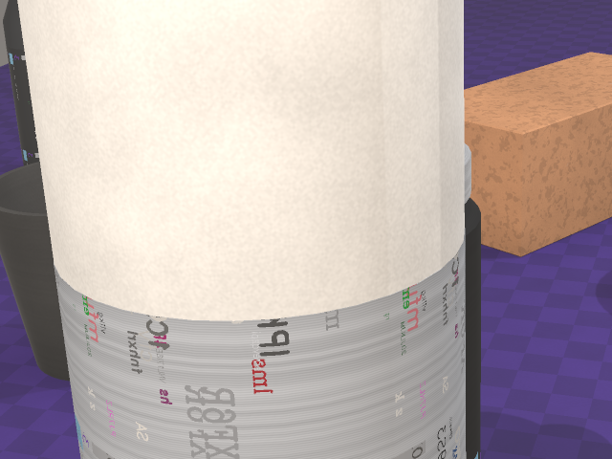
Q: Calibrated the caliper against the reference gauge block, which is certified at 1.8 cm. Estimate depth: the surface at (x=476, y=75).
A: 101.3 cm.
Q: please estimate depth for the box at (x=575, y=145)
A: 64 cm.
